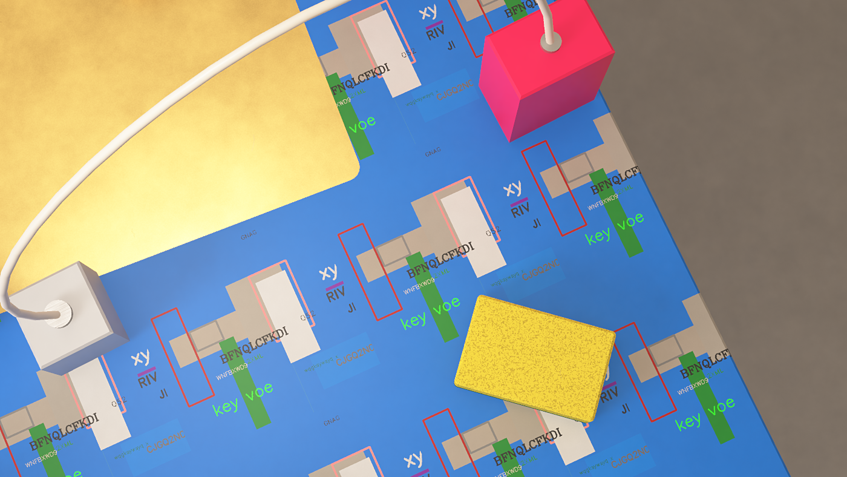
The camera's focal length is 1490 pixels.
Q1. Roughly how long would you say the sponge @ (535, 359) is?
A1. 111 millimeters

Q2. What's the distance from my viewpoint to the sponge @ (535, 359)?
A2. 1150 millimeters

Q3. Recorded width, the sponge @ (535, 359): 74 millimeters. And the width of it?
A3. 74 millimeters

